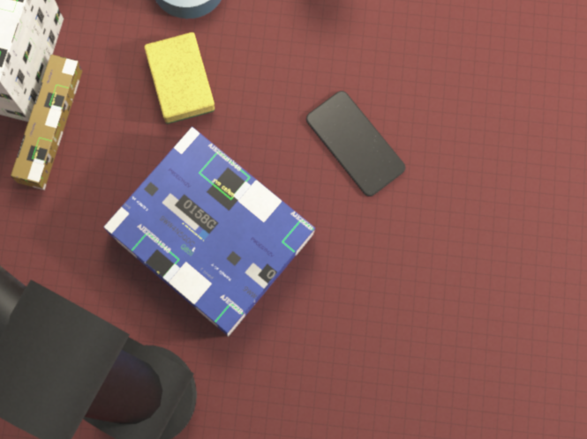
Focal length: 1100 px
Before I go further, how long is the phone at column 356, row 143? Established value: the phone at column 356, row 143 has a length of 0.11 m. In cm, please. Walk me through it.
Physical size ≈ 11.0 cm (your figure)
No estimate is needed, so the answer is 11.0 cm.
